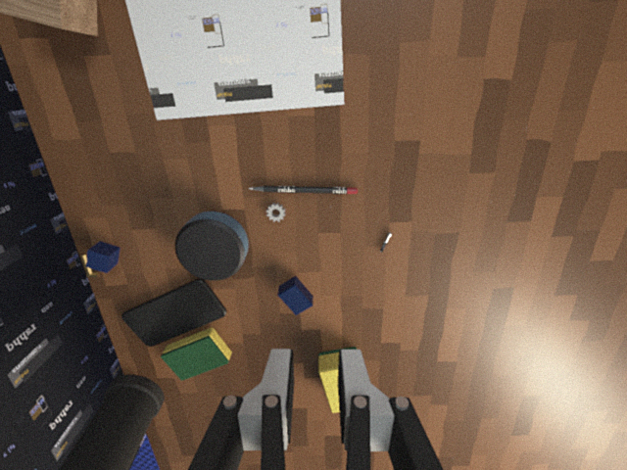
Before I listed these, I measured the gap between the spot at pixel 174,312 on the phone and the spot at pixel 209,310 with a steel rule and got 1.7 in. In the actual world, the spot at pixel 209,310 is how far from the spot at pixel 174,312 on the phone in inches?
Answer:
1.7
